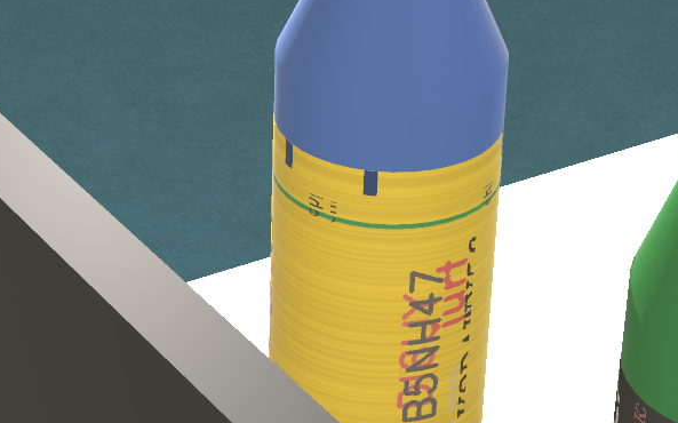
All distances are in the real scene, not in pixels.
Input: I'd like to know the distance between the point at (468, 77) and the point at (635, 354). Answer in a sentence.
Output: Between the point at (468, 77) and the point at (635, 354), the distance is 10.9 centimetres.
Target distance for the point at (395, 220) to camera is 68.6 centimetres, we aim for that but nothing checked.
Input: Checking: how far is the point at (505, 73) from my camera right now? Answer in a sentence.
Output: The range from the camera to the point at (505, 73) is 64 centimetres.
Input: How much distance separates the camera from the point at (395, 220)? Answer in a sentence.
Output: The camera sees the point at (395, 220) at a depth of 63.6 centimetres.
